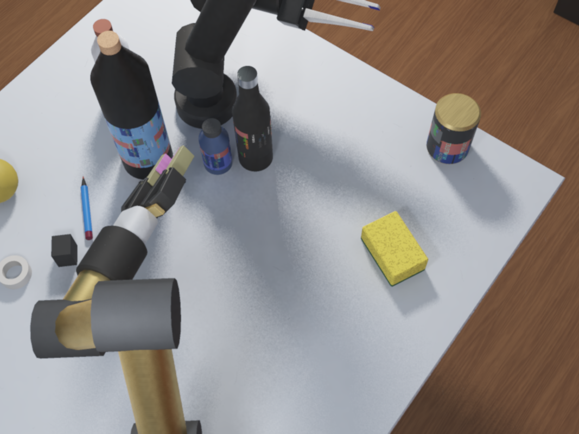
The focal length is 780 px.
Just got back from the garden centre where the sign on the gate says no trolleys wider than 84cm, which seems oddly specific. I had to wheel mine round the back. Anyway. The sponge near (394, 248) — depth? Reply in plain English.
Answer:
122cm, roughly.
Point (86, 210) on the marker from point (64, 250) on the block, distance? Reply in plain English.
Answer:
It comes to 9cm.
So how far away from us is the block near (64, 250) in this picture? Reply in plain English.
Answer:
It's about 122cm away.
